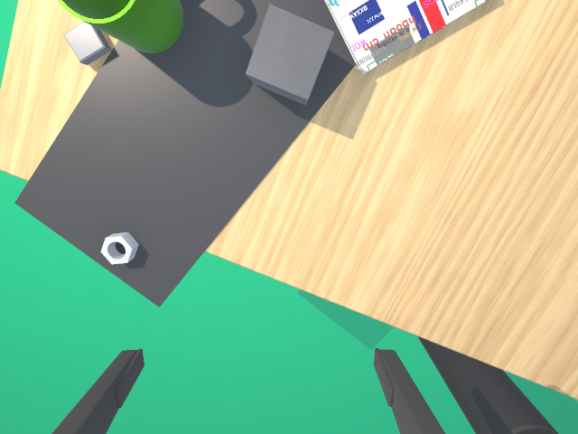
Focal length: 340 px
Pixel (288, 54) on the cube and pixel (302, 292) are 93.9 centimeters apart.
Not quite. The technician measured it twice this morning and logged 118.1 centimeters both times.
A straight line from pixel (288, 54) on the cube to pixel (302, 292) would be 118.1 centimeters long.
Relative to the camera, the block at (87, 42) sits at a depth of 43.2 centimeters.
